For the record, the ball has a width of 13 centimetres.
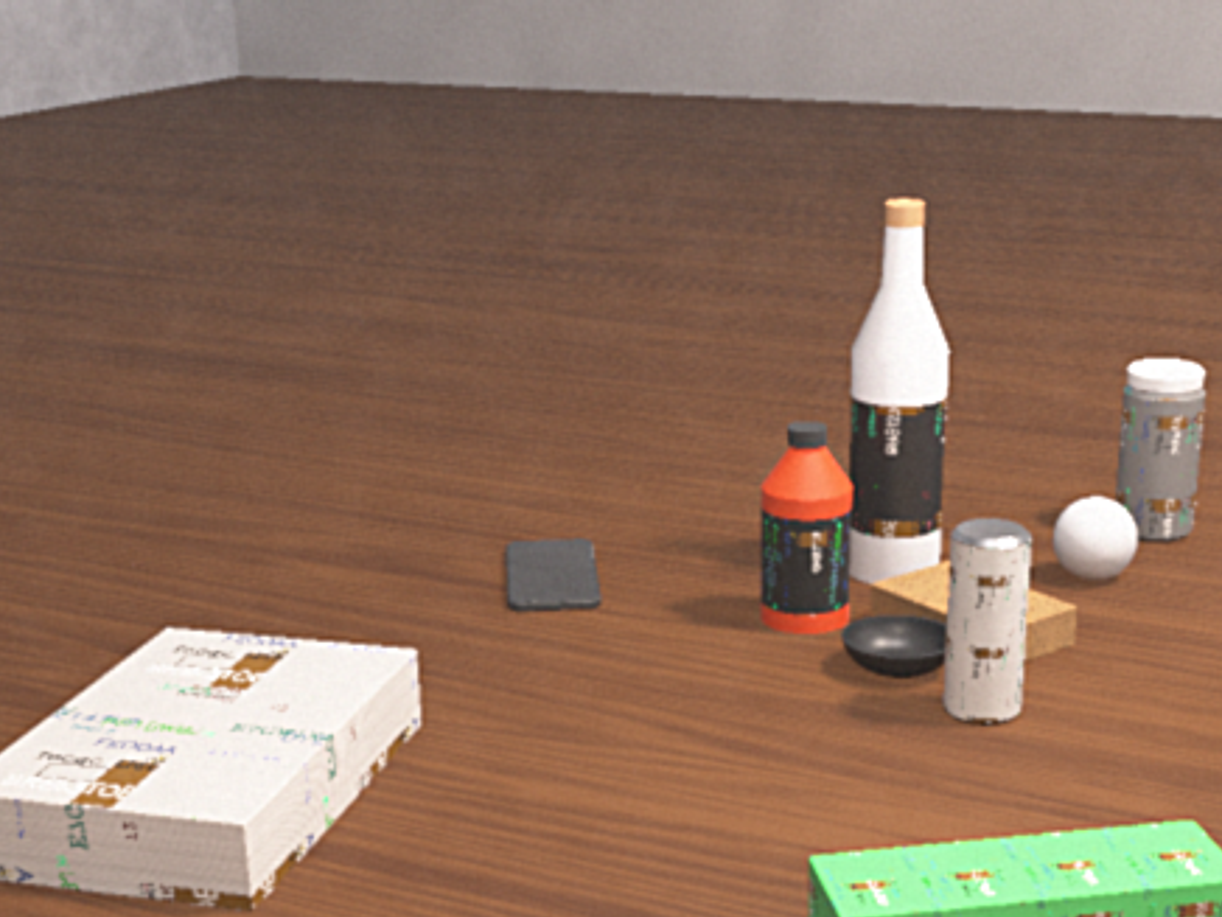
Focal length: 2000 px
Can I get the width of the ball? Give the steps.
Real span = 13.0 cm (given)
So the width is 13.0 cm.
